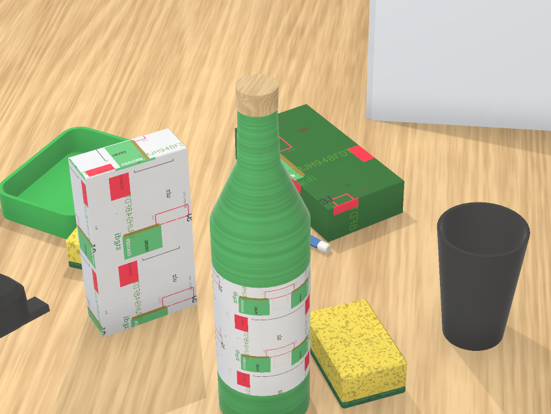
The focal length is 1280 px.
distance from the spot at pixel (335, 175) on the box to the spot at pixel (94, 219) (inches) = 11.7
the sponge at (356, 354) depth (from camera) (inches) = 41.8
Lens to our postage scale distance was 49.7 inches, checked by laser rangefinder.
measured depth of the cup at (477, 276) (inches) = 41.7
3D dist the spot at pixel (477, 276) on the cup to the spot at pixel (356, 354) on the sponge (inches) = 4.7
